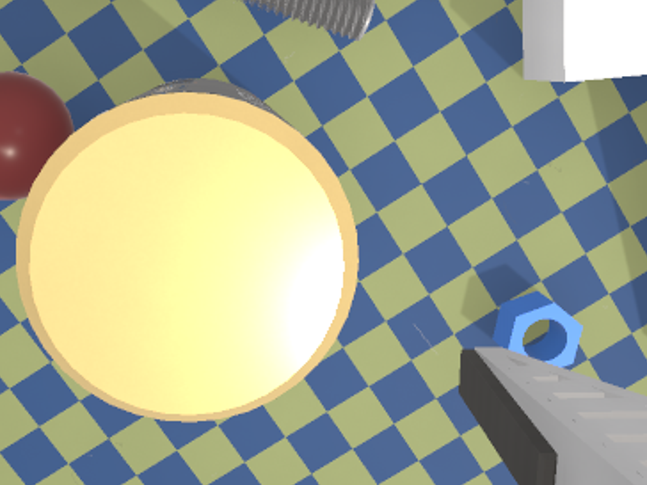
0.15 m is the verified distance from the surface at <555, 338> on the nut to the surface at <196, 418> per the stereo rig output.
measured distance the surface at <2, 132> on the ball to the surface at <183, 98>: 0.077 m.
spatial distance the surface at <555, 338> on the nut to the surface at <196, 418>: 0.15 m.
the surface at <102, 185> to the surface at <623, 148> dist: 0.182 m.
